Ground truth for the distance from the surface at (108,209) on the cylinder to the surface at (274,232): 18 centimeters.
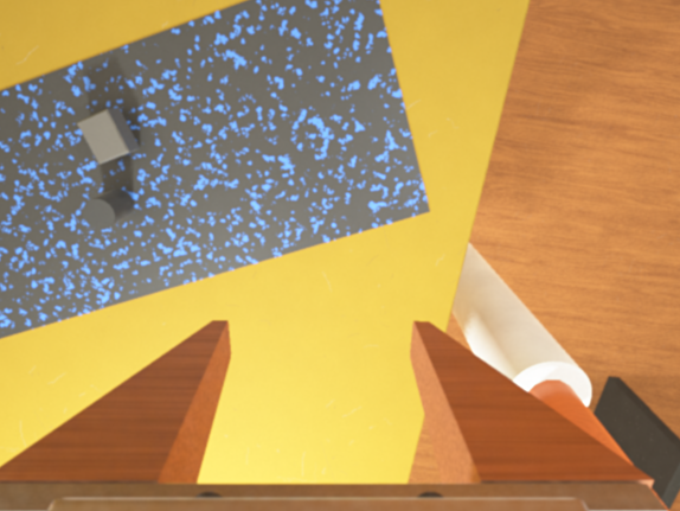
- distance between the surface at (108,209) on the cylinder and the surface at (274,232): 18 centimeters
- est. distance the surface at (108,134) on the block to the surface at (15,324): 30 centimeters
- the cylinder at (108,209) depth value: 48 centimeters
